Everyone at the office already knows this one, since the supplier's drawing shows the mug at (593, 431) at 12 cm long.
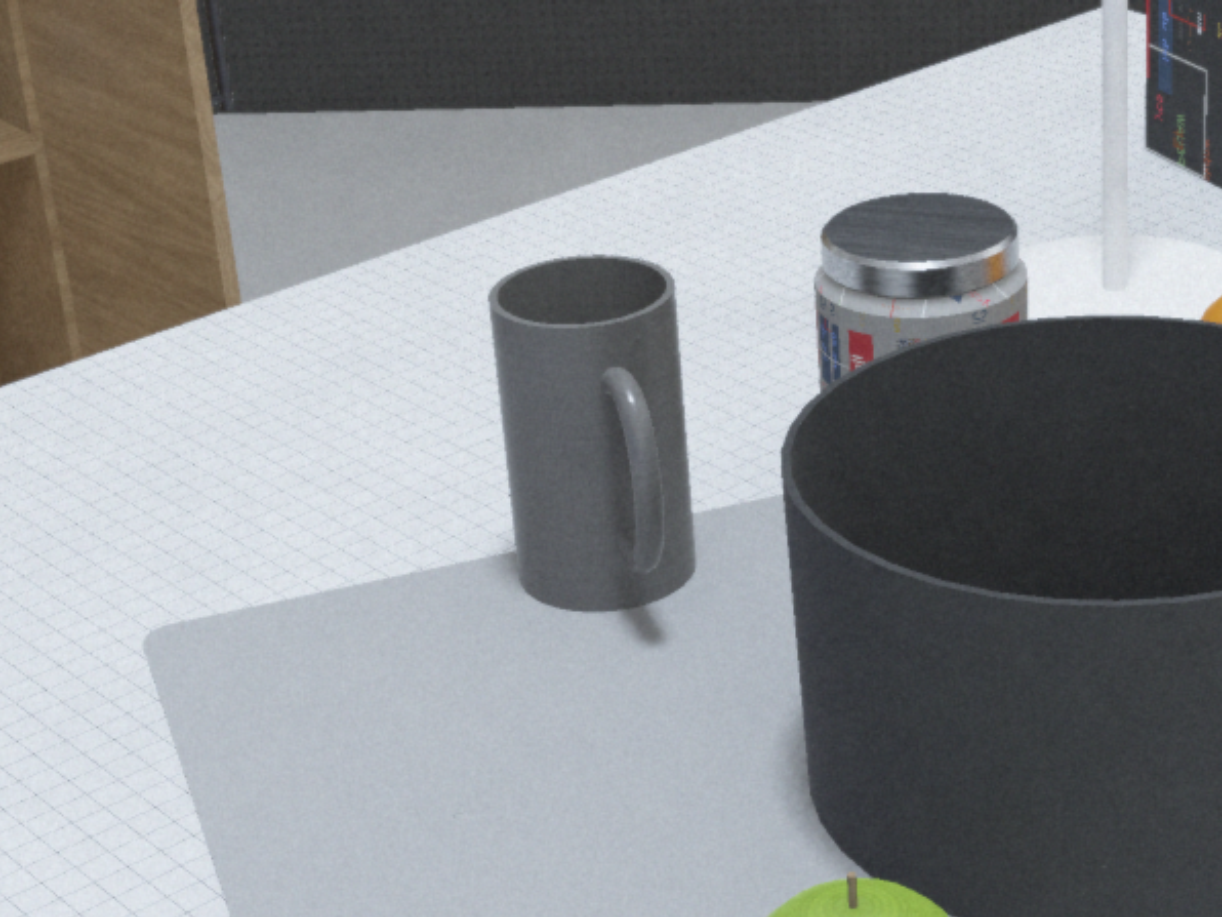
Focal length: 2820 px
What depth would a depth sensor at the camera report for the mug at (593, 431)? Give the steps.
Real span = 12.0 cm (given)
Edges: (577, 258), (616, 610)
Apparent span = sqrt((616 - 577)^2 + (610 - 258)^2) = 354 px
Depth = focal length * real span / apparent span = 2820 * 12.0 / 354 = 95.6 cm
